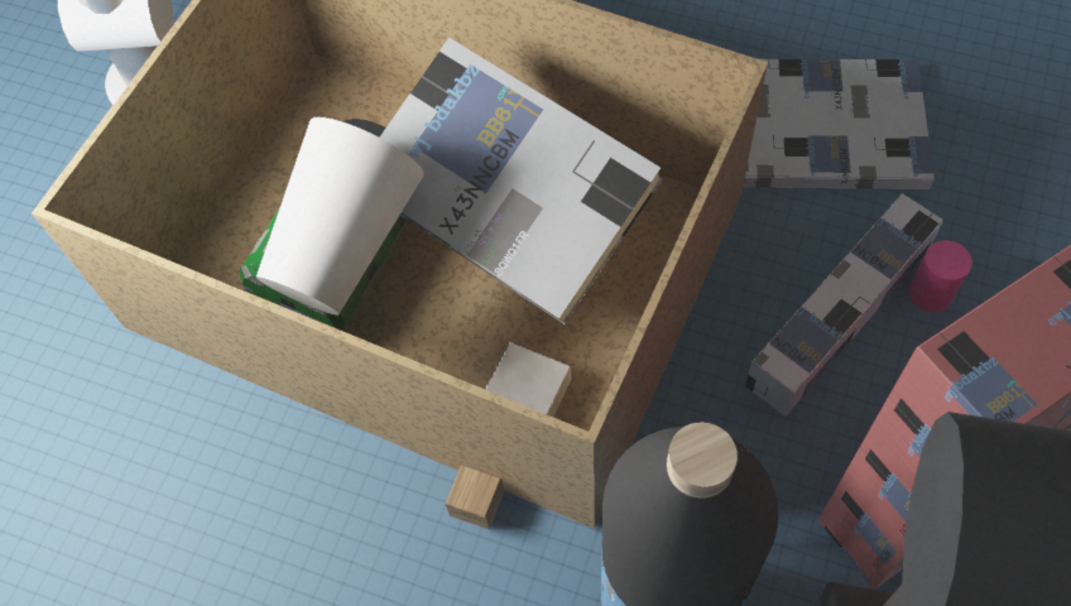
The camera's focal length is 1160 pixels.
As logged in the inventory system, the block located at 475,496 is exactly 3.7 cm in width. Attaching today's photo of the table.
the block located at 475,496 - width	3.7 cm
